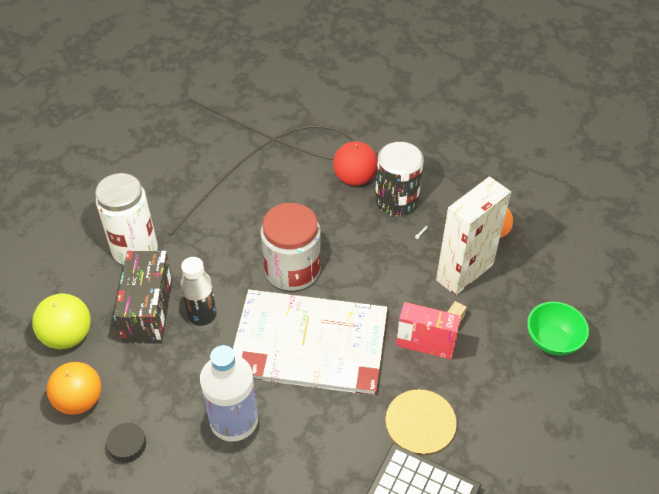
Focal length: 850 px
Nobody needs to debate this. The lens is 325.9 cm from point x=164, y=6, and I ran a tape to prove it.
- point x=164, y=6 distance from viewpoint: 325.9 cm
